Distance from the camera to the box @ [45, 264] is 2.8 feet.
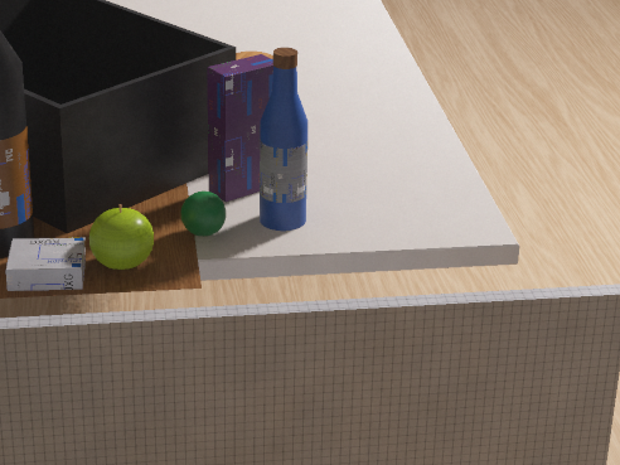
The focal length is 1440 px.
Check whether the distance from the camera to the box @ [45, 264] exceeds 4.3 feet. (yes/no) no
